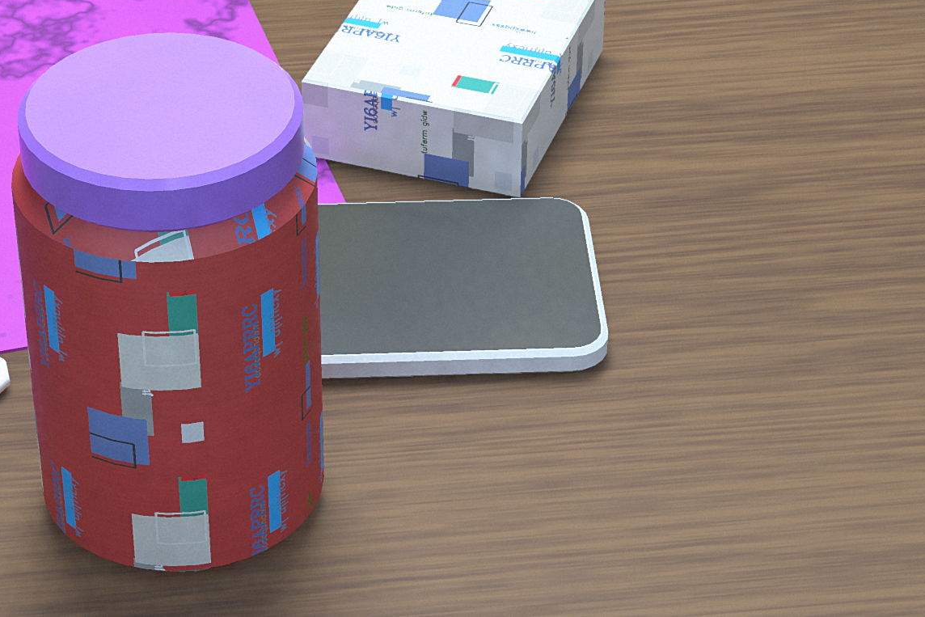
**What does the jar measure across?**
73 millimeters

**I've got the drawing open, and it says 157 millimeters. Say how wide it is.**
157 millimeters

